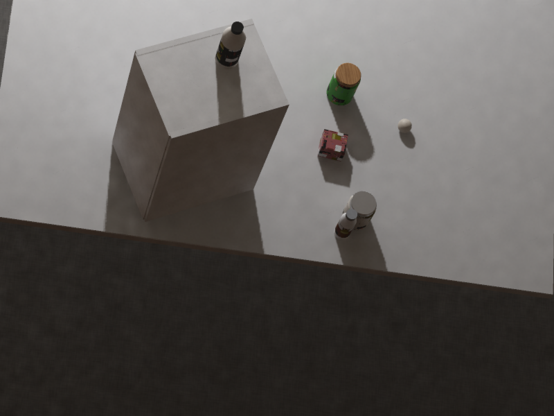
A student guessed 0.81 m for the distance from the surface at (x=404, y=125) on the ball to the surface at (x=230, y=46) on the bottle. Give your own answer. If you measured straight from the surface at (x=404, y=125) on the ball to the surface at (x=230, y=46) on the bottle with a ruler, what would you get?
0.85 m
